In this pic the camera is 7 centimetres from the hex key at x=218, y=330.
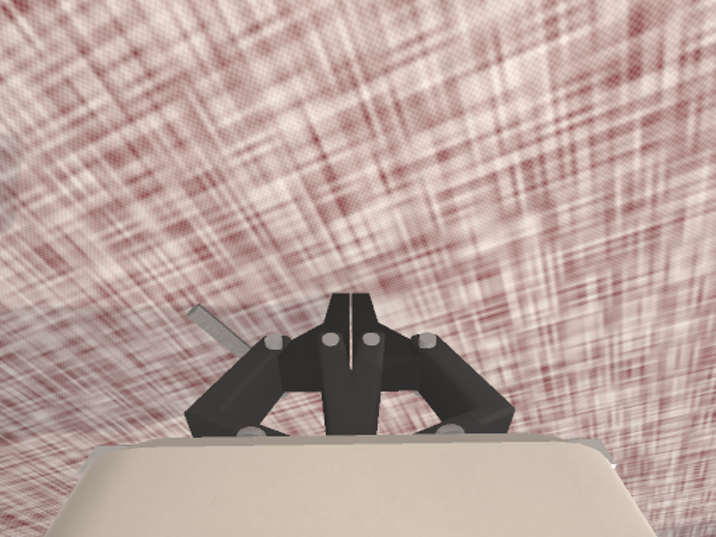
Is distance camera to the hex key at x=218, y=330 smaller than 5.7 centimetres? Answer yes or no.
no
